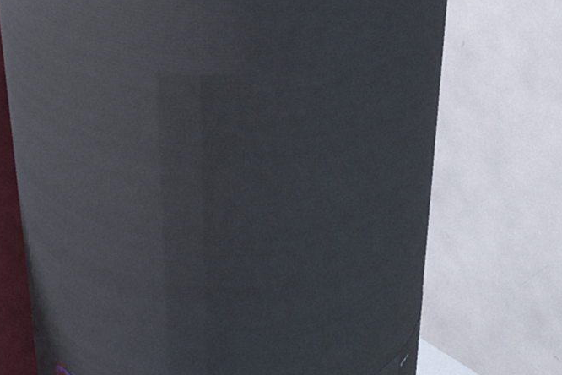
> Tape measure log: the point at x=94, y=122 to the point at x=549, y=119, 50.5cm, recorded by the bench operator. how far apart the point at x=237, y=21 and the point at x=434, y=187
57.8cm.
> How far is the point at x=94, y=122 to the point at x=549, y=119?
50.5cm.
